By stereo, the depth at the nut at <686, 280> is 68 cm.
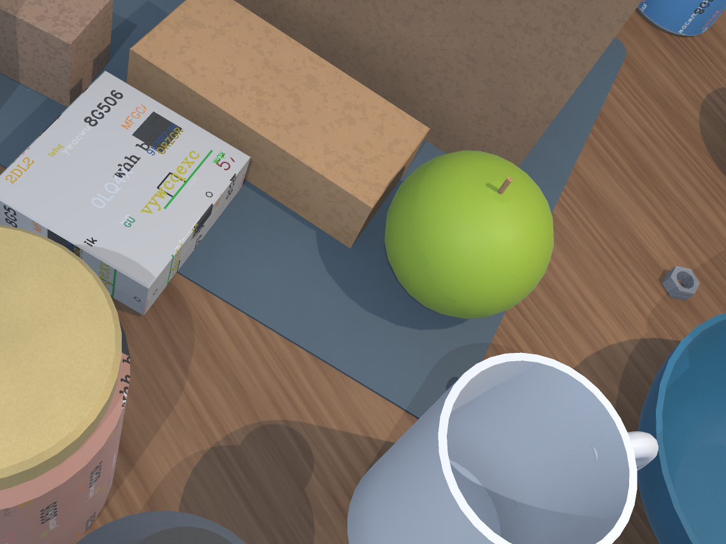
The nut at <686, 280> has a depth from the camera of 68 cm.
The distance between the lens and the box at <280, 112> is 57.9 cm.
